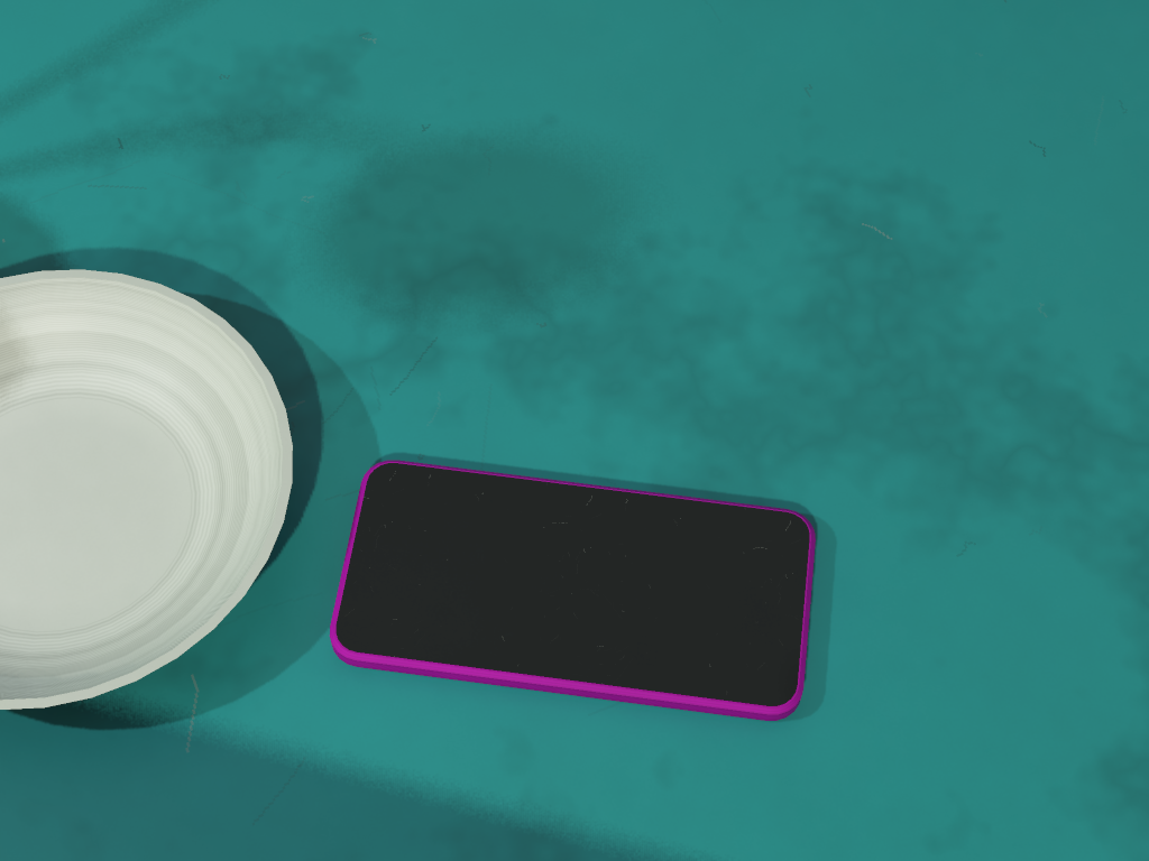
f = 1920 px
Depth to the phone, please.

58.1 cm

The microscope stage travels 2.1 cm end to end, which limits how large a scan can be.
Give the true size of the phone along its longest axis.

14.2 cm

